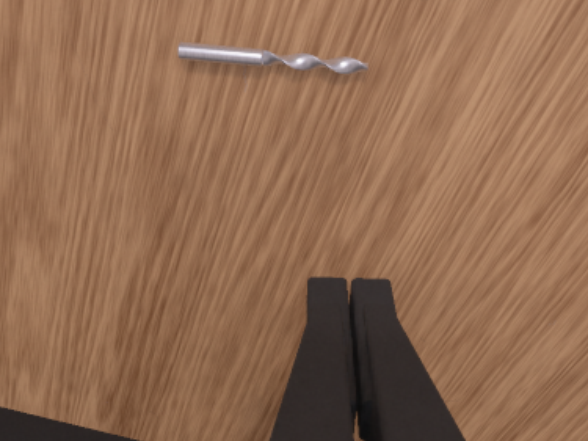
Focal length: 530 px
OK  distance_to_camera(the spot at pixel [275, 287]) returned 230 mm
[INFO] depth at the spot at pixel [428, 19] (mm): 162
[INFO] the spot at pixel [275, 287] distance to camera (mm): 230
